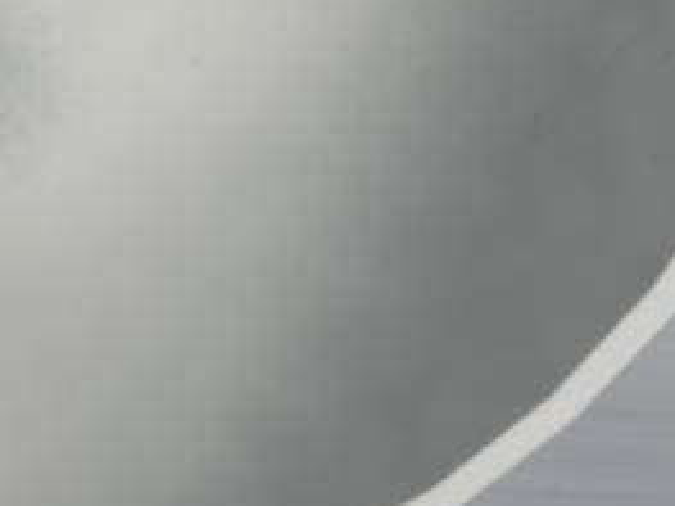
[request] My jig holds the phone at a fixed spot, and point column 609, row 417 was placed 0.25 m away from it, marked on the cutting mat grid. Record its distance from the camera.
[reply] 0.25 m from the camera.
